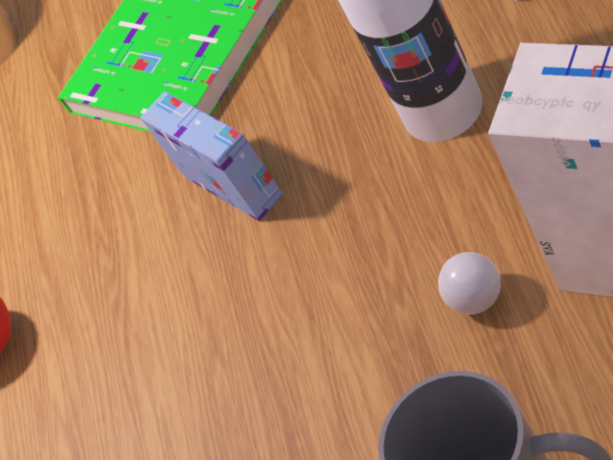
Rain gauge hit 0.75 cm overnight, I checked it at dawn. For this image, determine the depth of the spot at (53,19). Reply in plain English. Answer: Somewhere near 127.2 cm.
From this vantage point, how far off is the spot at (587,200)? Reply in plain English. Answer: Somewhere near 82.1 cm.
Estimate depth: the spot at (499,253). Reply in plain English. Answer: Around 95.9 cm.
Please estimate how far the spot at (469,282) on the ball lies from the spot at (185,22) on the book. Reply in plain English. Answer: They're about 38.5 cm apart.
